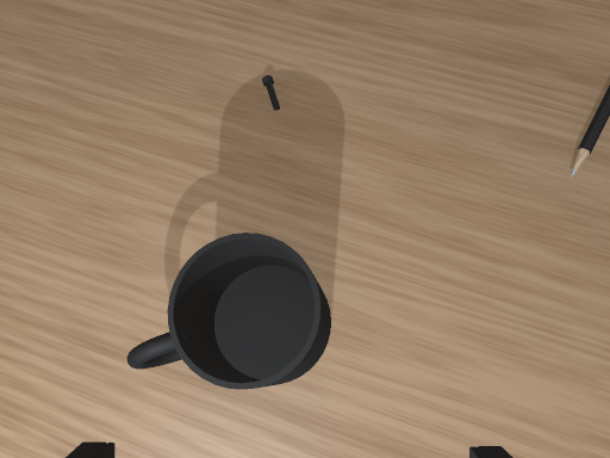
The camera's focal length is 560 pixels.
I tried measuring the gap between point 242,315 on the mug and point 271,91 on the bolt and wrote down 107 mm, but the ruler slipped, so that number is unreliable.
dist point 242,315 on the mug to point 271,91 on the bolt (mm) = 156
